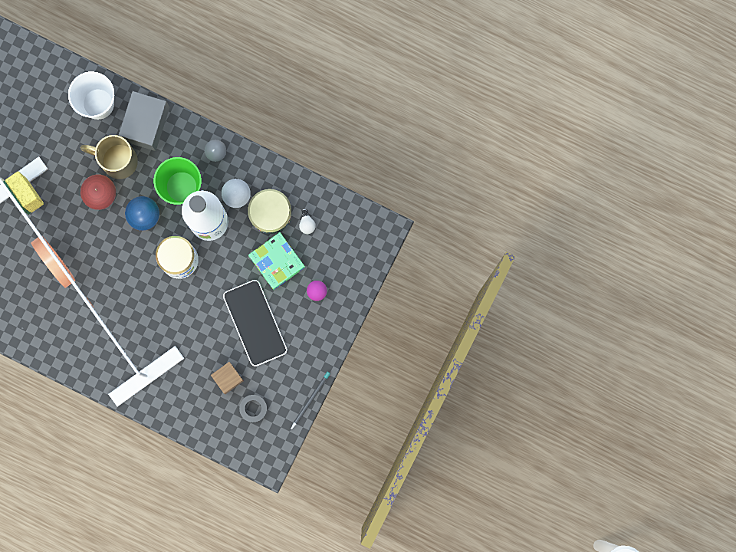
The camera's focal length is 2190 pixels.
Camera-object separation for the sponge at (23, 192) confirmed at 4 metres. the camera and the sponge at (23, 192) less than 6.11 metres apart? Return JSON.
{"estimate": true}

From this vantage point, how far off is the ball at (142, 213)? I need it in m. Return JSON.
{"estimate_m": 4.07}

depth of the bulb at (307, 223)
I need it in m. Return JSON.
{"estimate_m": 4.1}

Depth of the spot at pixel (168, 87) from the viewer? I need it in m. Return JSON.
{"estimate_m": 4.98}

